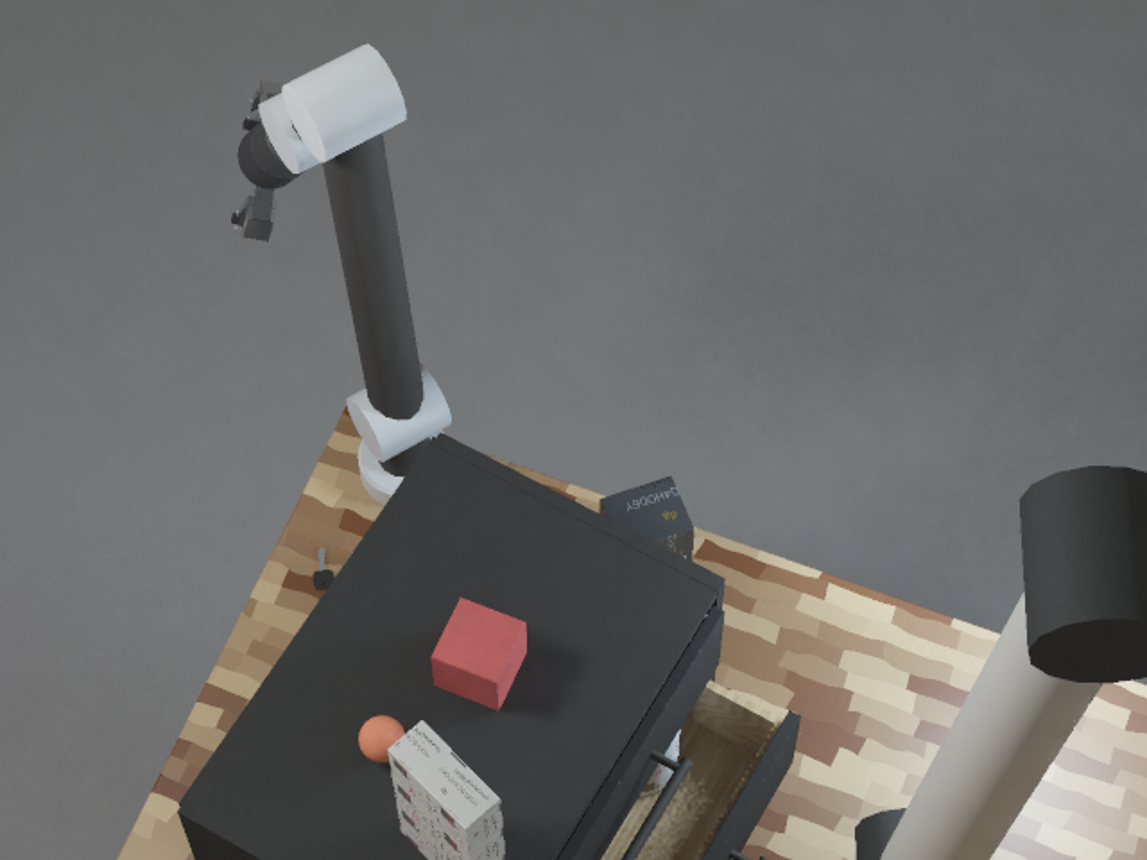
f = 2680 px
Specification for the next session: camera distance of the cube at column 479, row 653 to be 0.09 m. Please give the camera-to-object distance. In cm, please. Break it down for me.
Actual size ≈ 7.1 cm
Endpoints: (441, 638), (517, 668)
Size in pixels = √((517 - 441)² + (668 - 638)²) = 82 px
Depth = focal length × actual size / size in pixels = 2680 × 7.1 / 82 = 232.0 cm
